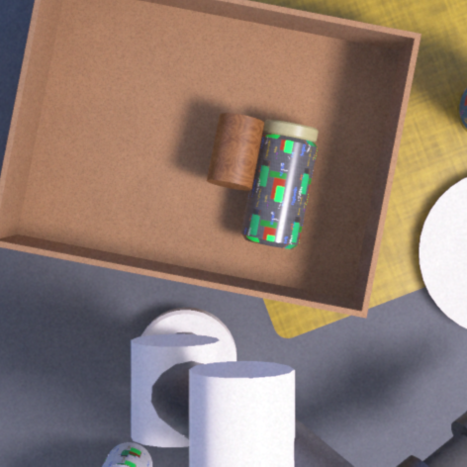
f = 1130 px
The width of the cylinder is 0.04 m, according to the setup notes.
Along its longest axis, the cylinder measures 0.07 m.
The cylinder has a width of 0.04 m.
